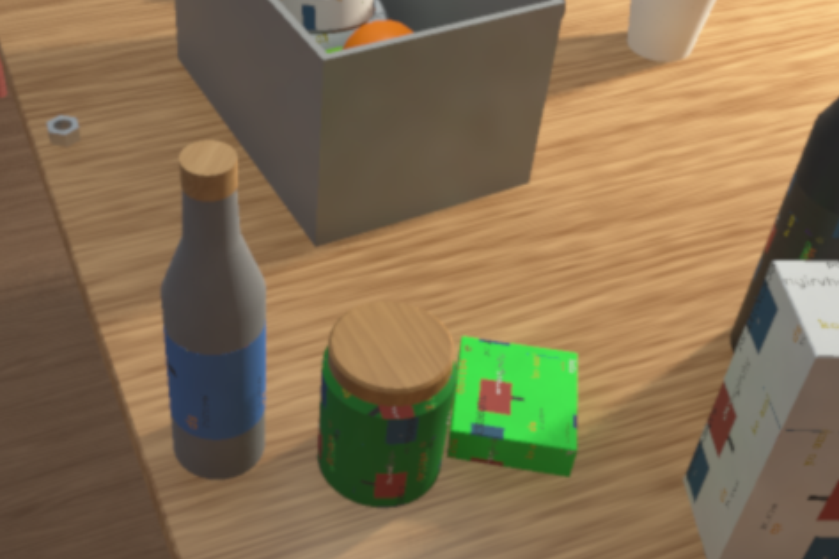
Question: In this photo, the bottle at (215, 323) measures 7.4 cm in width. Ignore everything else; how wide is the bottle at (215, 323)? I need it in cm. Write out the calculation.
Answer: Real span = 7.4 cm (your figure)
Answer: 7.4 cm
